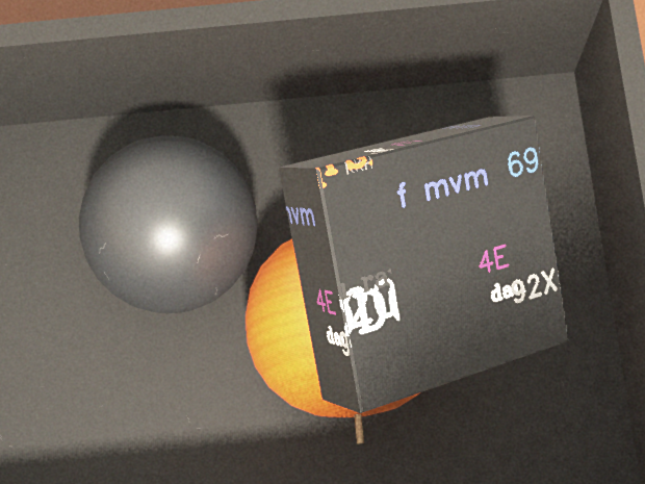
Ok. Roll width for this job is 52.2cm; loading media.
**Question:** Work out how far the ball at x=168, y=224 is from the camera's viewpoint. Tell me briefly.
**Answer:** Looks like 45.3cm.

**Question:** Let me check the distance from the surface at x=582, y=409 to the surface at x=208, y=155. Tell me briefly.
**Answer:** It's about 17.2cm.

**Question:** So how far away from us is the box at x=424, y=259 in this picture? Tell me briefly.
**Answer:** I'd estimate 40.8cm.

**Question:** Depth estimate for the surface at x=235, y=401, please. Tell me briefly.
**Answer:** It's about 50cm away.

